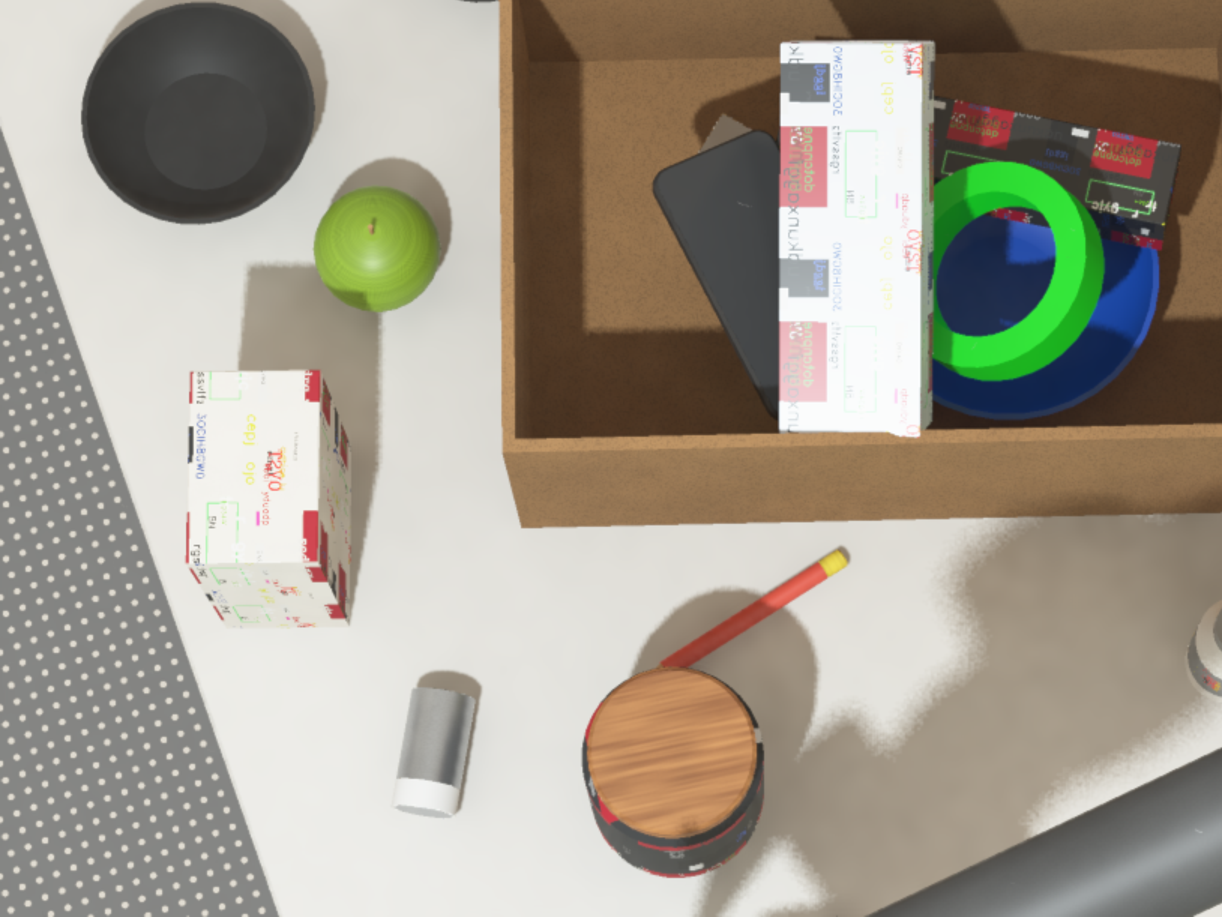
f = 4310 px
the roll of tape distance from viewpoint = 7 feet
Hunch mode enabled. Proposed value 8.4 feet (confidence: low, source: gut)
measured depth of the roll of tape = 7 feet
